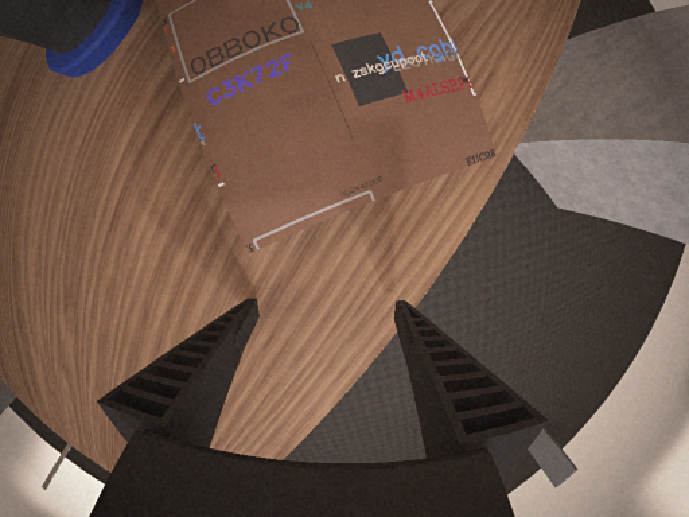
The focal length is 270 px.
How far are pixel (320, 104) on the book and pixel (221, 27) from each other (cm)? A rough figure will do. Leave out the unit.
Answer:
7
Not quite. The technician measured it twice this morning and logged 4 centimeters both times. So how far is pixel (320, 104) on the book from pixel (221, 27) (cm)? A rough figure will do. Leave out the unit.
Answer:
4
